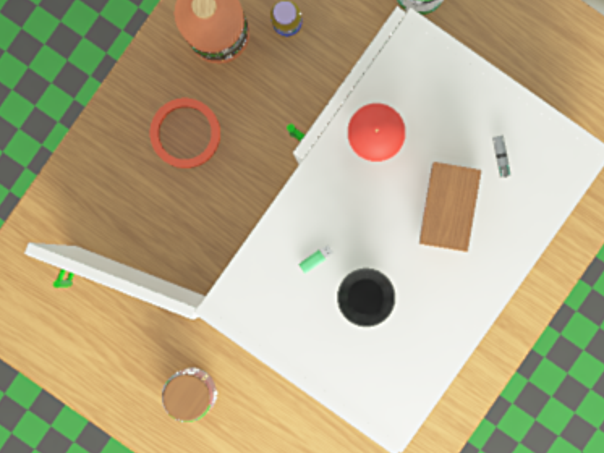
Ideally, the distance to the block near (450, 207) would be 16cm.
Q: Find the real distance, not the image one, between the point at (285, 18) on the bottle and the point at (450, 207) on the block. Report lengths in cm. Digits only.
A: 51
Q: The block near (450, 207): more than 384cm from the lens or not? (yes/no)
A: no
